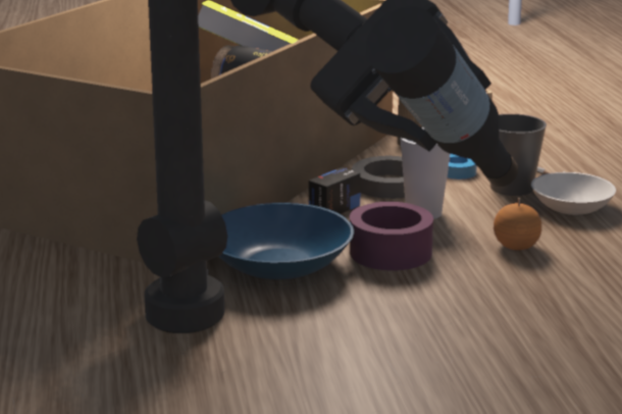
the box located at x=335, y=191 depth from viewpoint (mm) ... 1601
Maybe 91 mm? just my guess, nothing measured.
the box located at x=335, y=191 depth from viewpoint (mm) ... 1601
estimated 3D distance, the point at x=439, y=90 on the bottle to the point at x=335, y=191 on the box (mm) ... 690
